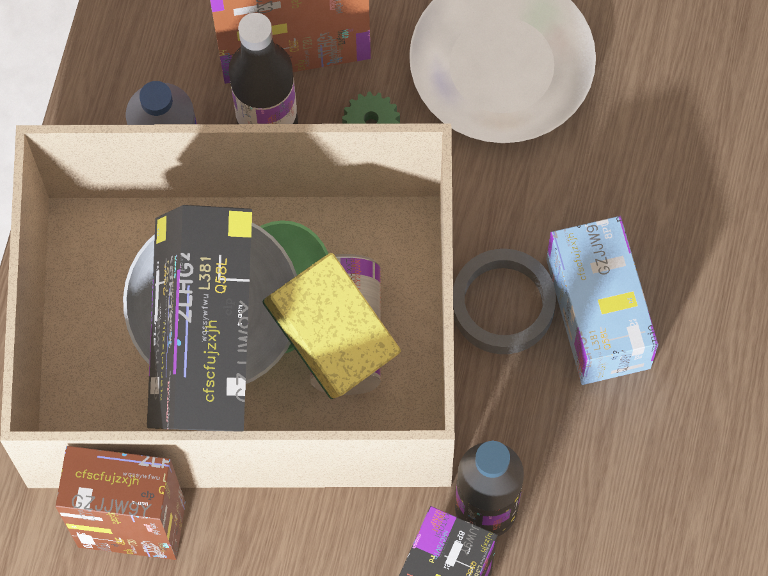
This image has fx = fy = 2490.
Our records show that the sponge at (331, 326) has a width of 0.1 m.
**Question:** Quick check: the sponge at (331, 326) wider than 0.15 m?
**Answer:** No.

